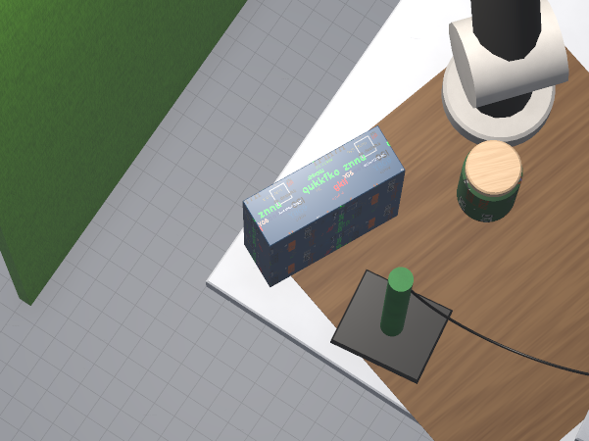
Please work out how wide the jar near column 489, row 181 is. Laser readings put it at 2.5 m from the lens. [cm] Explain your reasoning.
Distance = 250.0 cm (your figure)
Endpoints: (461, 171), (518, 190)
Apparent size = sqrt((518 - 461)**2 + (190 - 171)**2) = 60 px
Focal length ~ 2780 px
Actual size = distance * apparent size / focal length = 250.0 * 60 / 2780 = 5.4 cm
